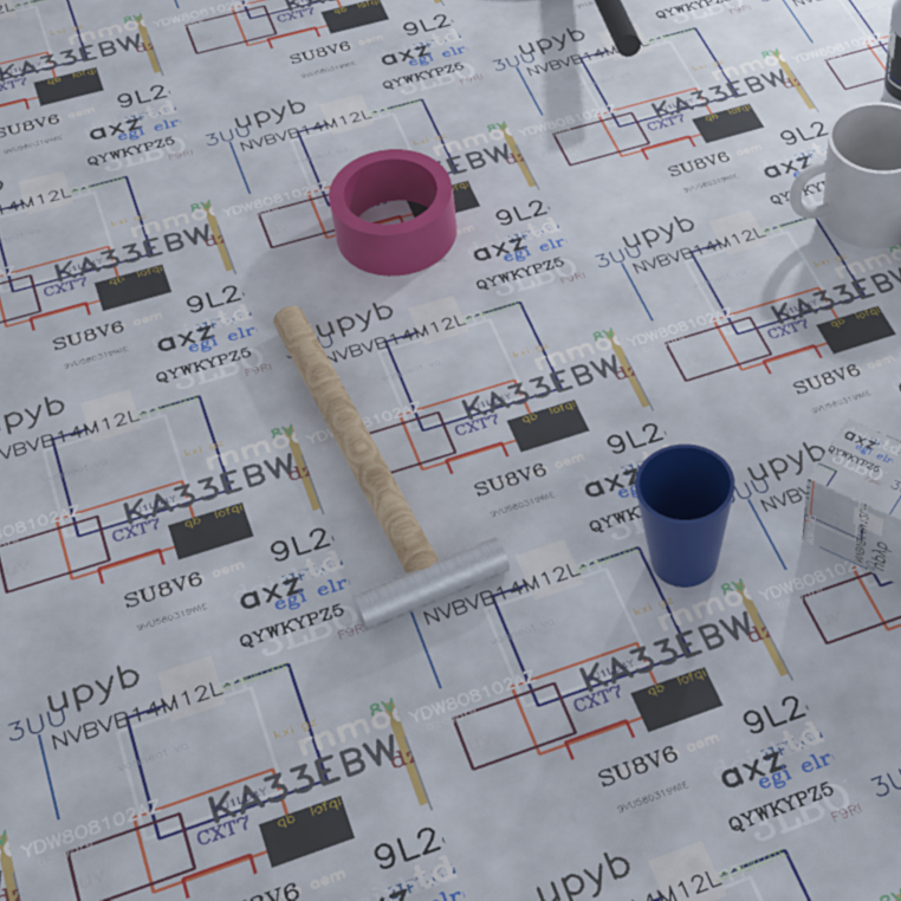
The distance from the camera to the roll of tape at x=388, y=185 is 1.7 m.
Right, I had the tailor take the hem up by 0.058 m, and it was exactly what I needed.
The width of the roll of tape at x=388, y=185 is 0.1 m.
